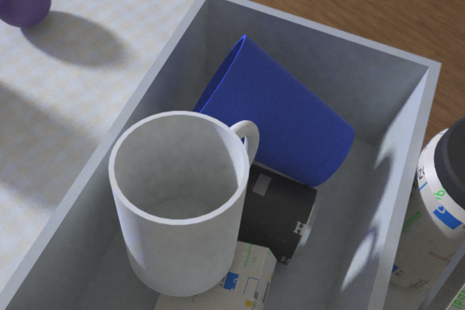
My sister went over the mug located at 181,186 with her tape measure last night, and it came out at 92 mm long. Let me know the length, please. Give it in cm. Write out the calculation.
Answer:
Real size = 9.2 cm, as given
There's nothing to calculate: the length is 9.2 cm.
